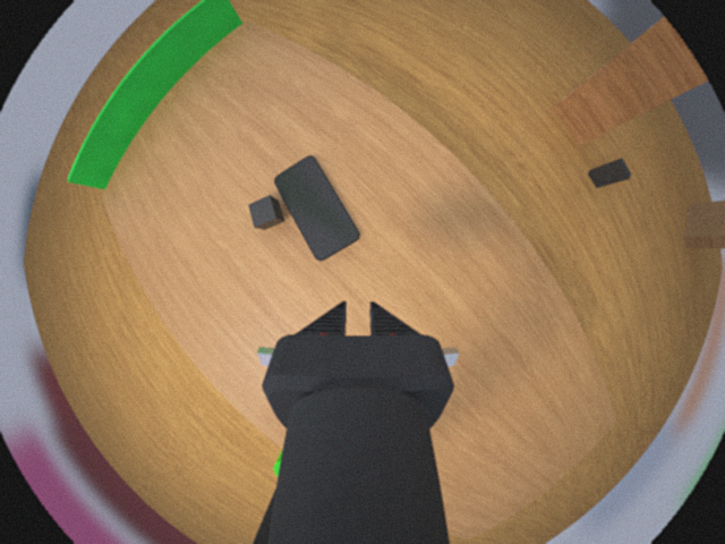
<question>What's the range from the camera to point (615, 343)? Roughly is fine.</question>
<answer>92 cm</answer>
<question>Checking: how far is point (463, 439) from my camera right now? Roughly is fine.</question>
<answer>34 cm</answer>
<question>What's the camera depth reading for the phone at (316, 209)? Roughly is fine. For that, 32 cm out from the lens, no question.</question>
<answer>32 cm</answer>
